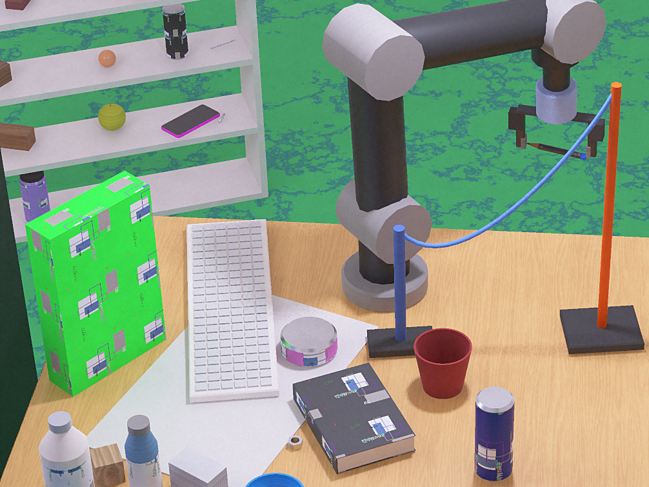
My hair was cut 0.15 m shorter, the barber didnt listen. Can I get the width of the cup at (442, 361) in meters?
0.07 m
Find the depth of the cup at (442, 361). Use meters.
2.83 m
